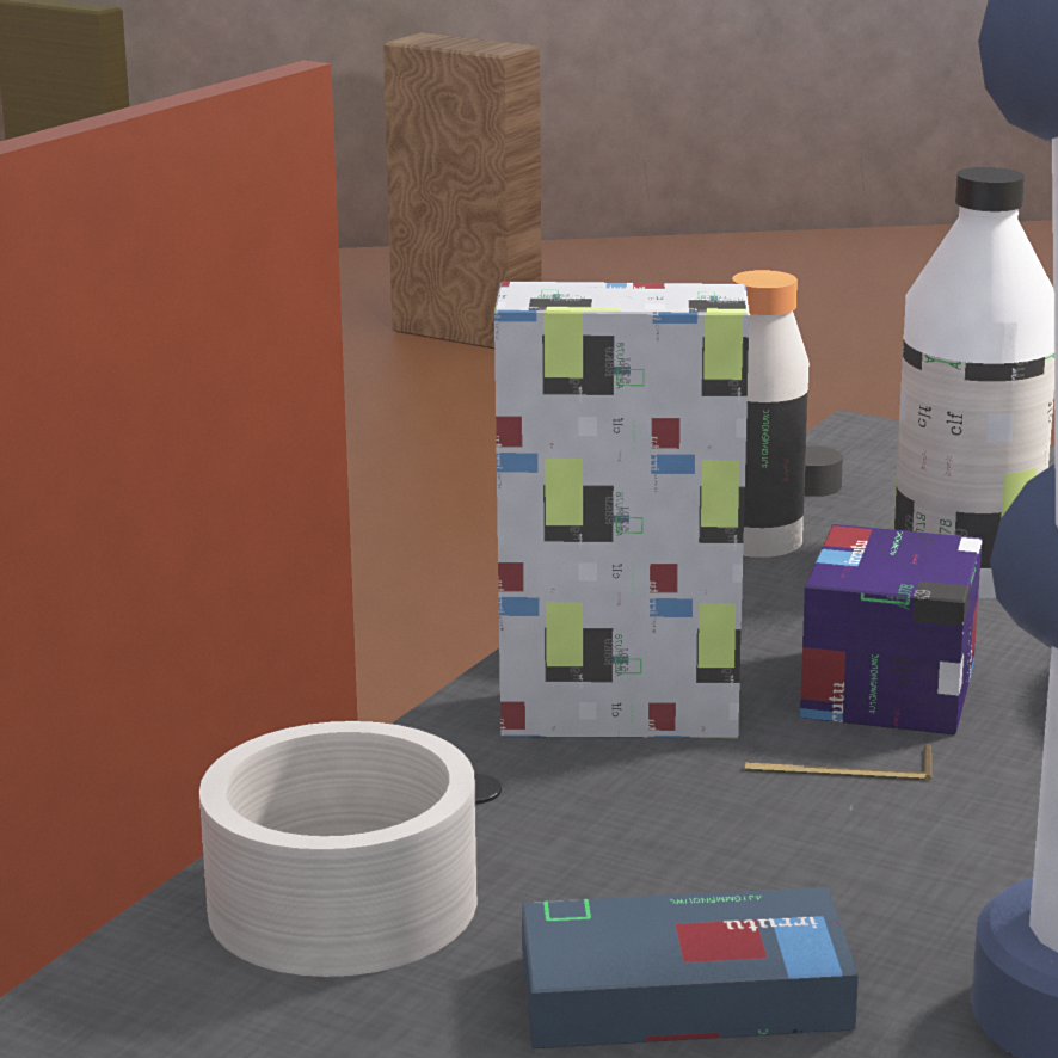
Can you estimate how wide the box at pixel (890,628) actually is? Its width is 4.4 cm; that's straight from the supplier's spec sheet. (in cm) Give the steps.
True span ≈ 4.4 cm (your figure)
Answer: 4.4 cm
